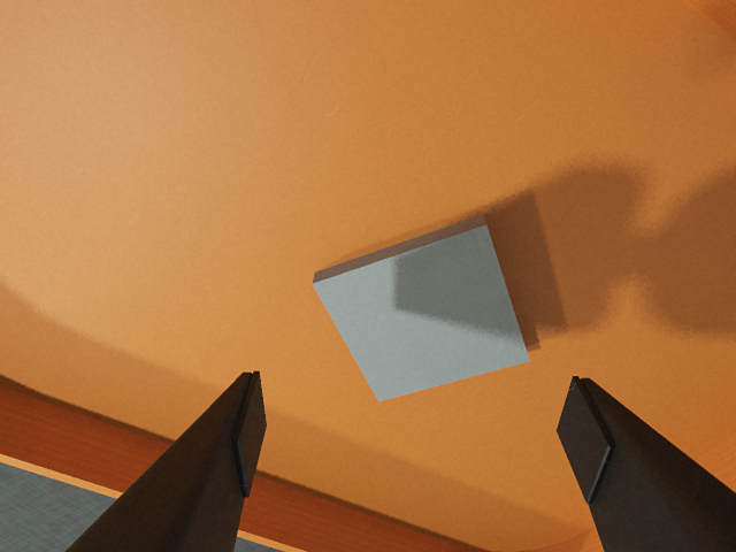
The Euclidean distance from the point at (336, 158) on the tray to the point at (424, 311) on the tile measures 5.2 cm.
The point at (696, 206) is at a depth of 13 cm.
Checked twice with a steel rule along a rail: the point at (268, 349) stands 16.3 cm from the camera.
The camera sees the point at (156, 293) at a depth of 15.2 cm.
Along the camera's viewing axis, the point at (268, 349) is 16.3 cm out.
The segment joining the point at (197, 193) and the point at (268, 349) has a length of 5.8 cm.
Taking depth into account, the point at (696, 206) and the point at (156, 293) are 15.9 cm apart.
